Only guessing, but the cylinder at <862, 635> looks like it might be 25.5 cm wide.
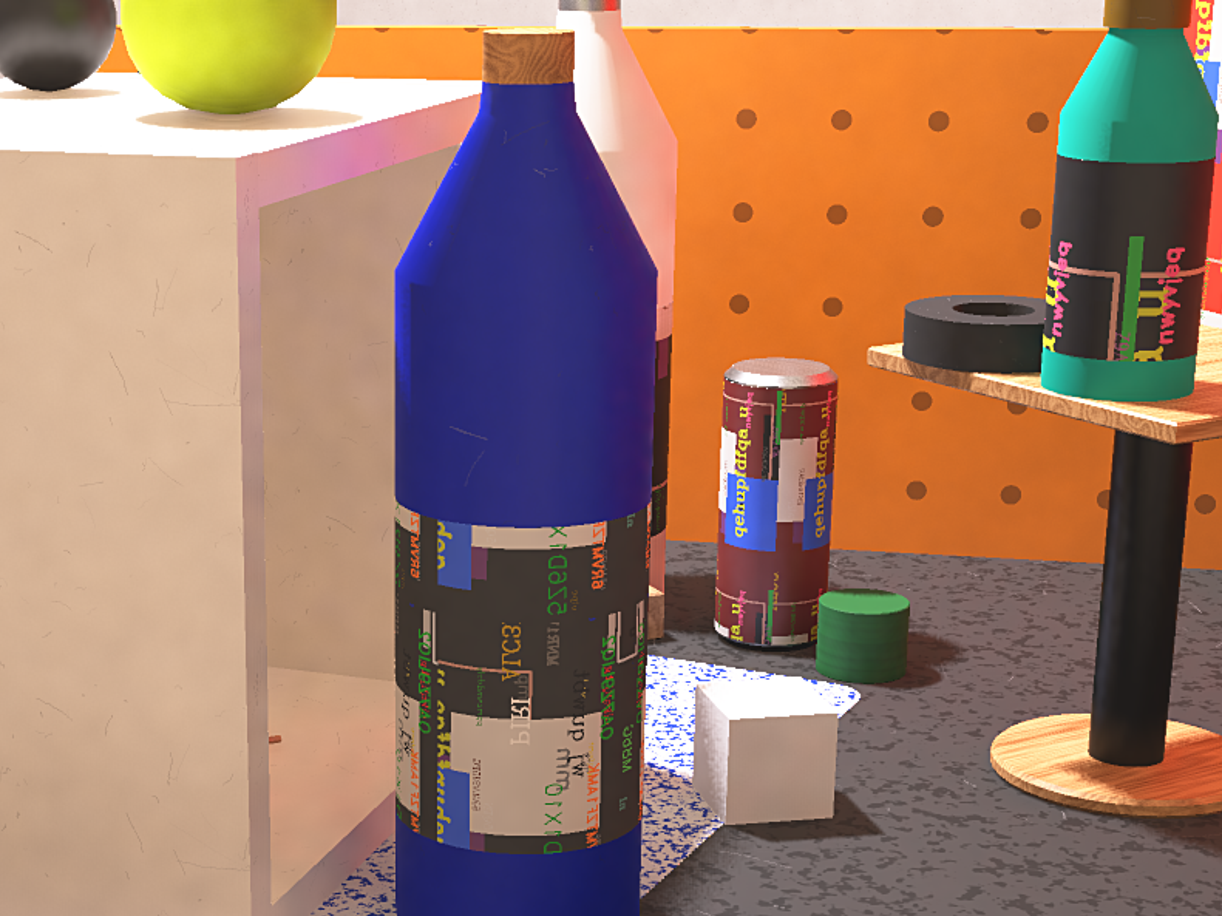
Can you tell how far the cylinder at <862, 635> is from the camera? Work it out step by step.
True span ≈ 4.0 cm
Endpoints: (817, 634), (906, 638)
Span in pixels = √((906 - 817)² + (638 - 634)²) = 89 px
Focal length ≈ 2480 px
Depth = focal length × true span / span in pixels = 2480 × 4.0 / 89 = 111.5 cm
